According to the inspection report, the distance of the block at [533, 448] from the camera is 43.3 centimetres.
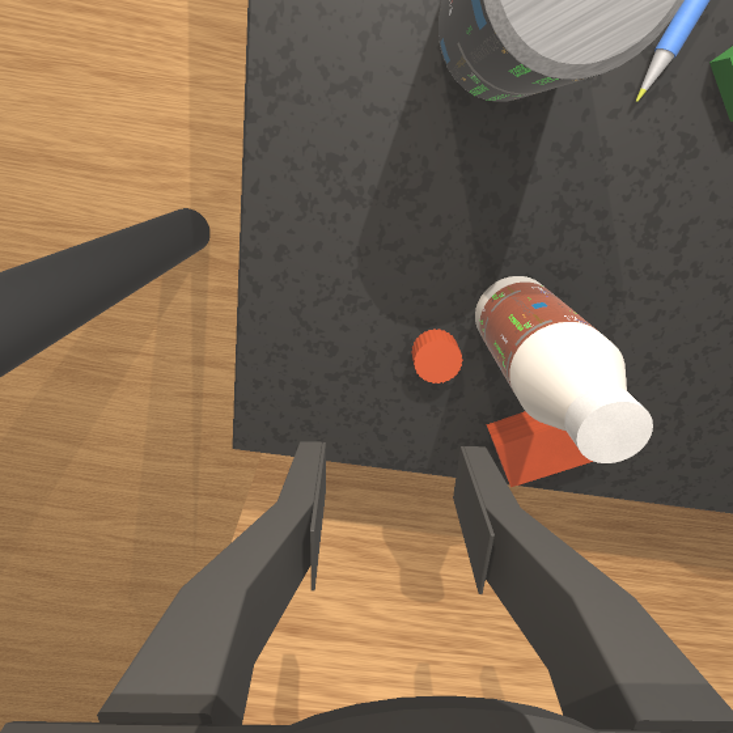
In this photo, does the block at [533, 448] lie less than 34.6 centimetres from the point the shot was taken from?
nope
